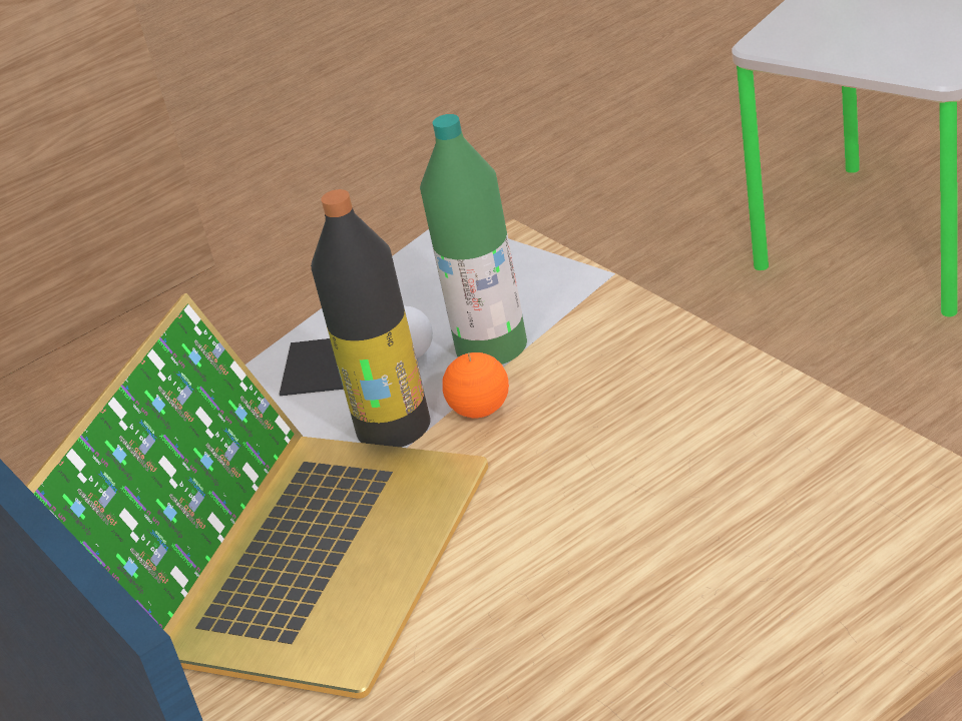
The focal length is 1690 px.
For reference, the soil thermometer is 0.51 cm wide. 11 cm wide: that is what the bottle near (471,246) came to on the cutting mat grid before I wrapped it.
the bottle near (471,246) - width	11 cm
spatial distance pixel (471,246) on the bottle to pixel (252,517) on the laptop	50 cm
